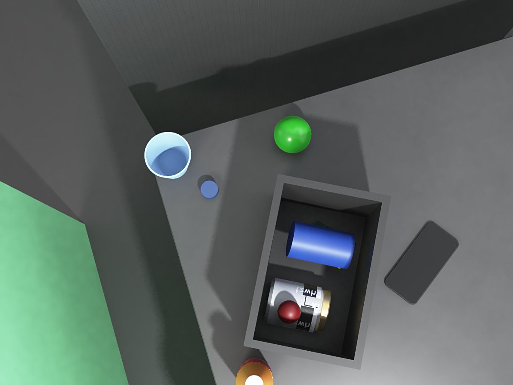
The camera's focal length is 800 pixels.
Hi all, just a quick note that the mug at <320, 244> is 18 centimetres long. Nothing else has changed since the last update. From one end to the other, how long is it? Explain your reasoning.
True size ~ 18.0 cm (from the question)
No estimate is needed, so the answer is 18.0 cm.
